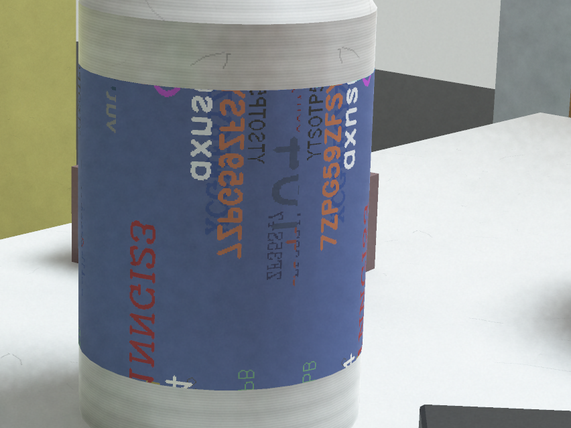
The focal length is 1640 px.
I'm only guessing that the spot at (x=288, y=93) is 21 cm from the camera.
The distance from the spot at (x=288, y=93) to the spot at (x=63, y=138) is 61 cm.
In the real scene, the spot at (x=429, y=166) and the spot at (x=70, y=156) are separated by 36 cm, point to point.
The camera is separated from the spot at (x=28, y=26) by 87 cm.
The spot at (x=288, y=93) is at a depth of 31 cm.
